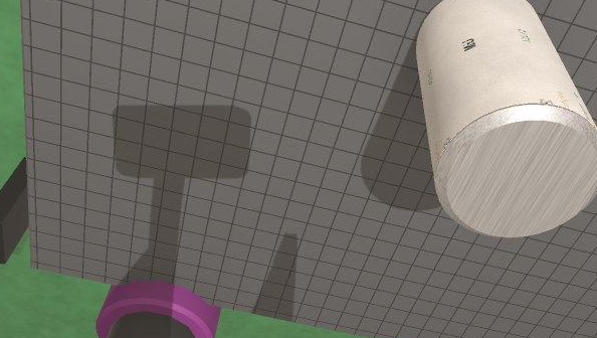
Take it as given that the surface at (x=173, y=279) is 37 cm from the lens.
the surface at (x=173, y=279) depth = 37 cm
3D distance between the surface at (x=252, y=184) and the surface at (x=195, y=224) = 4 cm
